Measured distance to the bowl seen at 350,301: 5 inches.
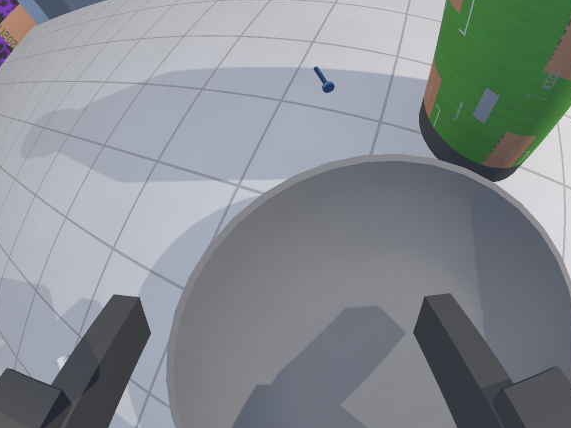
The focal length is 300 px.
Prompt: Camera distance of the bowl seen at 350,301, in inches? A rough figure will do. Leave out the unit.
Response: 5

